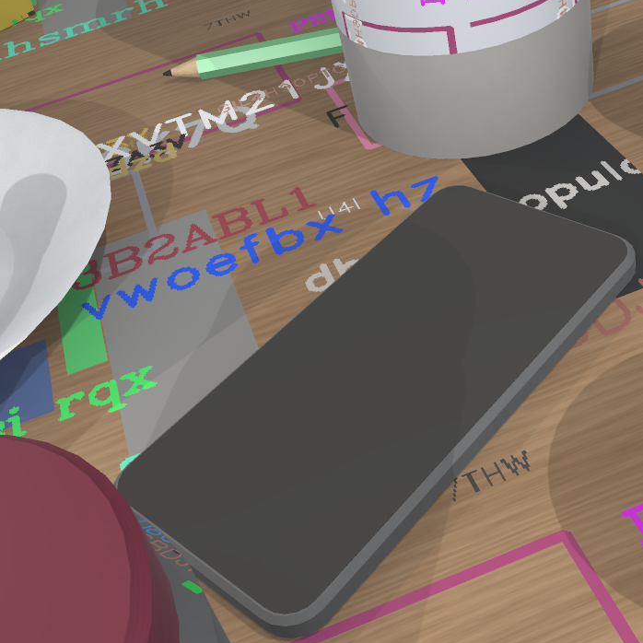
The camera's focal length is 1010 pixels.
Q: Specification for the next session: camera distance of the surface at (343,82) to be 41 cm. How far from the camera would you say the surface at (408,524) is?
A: 23.5 cm.
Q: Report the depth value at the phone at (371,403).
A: 25.8 cm.
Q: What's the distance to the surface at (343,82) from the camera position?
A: 39.7 cm.
